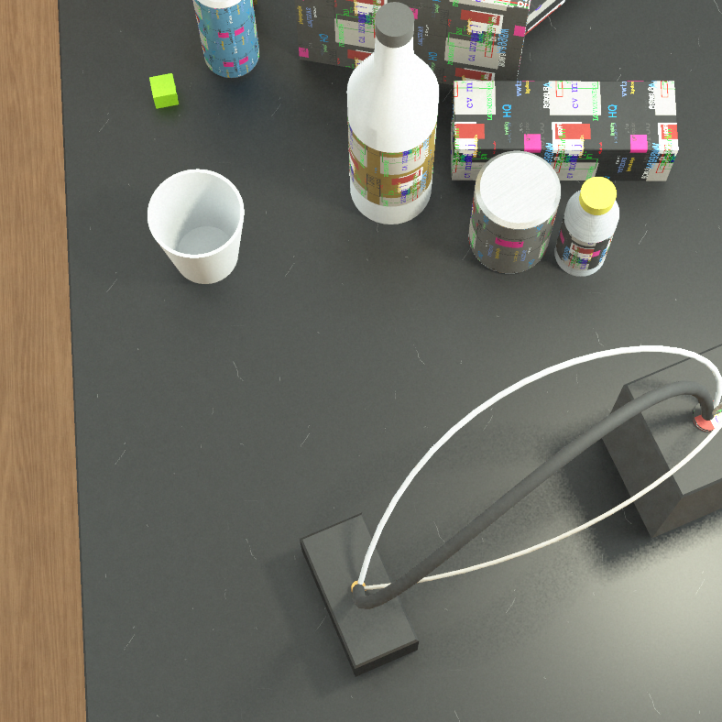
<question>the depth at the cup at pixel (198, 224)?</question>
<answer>1.49 meters.</answer>
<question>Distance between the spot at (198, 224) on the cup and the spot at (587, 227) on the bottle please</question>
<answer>0.36 meters.</answer>
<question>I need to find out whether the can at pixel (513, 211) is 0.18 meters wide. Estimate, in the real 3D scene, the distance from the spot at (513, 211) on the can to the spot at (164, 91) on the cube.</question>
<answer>0.37 meters.</answer>
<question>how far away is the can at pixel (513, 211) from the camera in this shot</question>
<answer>1.39 meters.</answer>
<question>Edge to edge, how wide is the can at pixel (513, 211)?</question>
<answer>0.07 meters.</answer>
